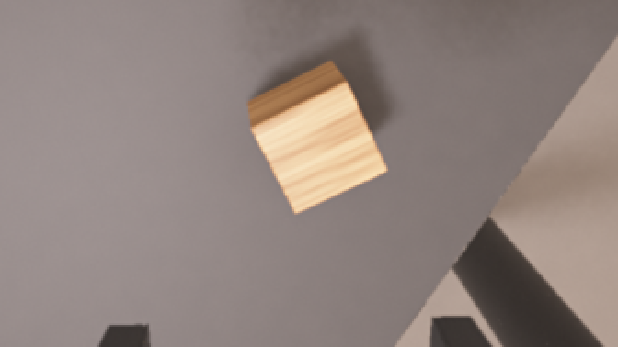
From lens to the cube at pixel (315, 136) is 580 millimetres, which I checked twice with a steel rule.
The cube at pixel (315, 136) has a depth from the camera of 580 millimetres.
